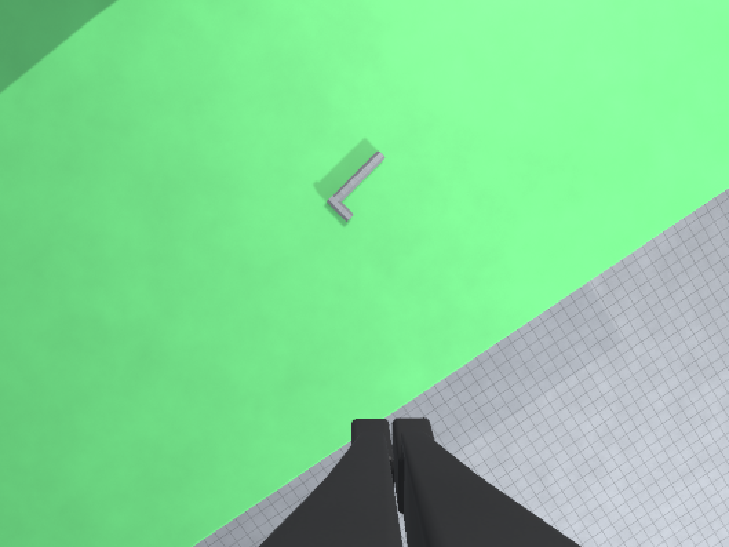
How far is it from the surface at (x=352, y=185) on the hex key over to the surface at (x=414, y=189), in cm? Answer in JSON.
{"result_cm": 5.6}

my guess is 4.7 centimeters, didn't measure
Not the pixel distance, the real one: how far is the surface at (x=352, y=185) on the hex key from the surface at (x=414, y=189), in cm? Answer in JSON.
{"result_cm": 5.6}

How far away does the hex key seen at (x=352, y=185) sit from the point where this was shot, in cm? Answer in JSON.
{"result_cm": 42.1}

